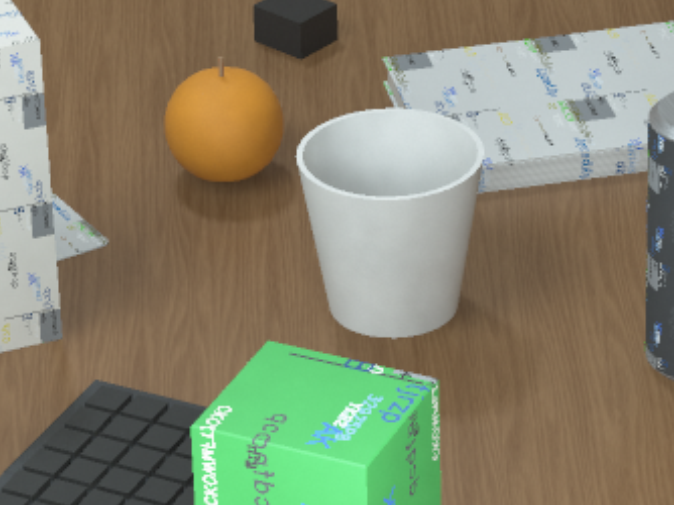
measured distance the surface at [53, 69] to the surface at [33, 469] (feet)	1.4
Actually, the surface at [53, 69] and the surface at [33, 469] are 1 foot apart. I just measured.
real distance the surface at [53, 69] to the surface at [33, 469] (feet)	1
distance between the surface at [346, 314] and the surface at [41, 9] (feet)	0.9
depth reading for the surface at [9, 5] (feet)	4.3
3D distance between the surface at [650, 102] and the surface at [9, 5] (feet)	0.9
